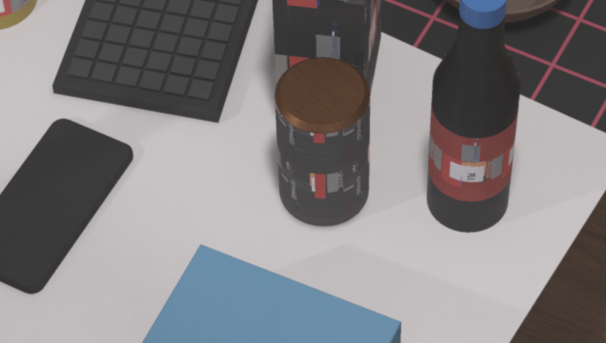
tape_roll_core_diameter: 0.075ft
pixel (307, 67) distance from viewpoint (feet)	5
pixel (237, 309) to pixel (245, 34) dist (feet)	1
